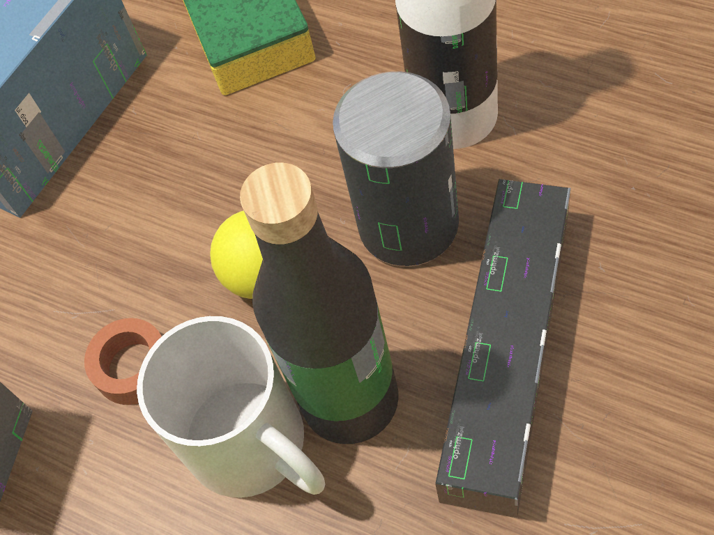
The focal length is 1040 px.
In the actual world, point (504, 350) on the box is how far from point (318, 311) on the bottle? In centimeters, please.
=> 15.3
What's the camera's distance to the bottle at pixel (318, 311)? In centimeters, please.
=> 48.3
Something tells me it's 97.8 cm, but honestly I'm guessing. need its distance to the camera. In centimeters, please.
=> 48.3
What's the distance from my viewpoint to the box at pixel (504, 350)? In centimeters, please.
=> 59.4
